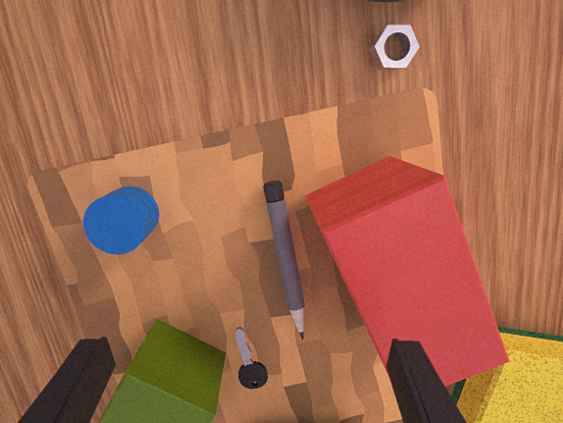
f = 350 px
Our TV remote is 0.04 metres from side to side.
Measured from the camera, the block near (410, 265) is 0.14 metres away.
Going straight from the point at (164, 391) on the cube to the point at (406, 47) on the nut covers 0.21 metres.
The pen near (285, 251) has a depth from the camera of 0.2 metres.
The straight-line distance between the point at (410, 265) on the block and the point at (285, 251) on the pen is 0.07 metres.
